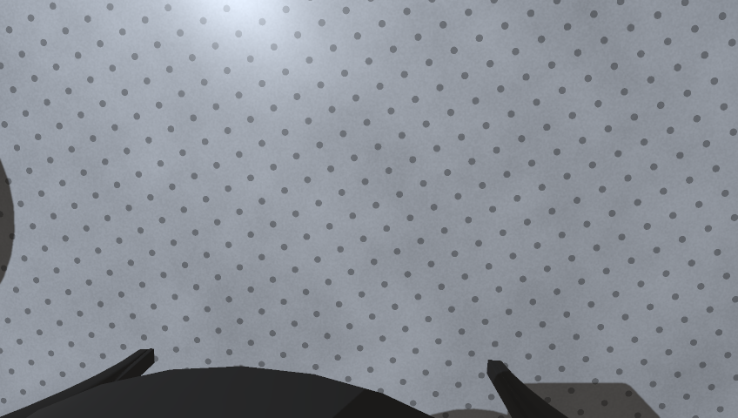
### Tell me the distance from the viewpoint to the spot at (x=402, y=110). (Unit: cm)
Around 10.6 centimetres.

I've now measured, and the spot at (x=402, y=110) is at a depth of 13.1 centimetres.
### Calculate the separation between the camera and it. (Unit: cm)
No need to estimate: it's 13.1 centimetres.

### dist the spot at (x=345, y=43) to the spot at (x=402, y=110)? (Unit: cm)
3.4 centimetres

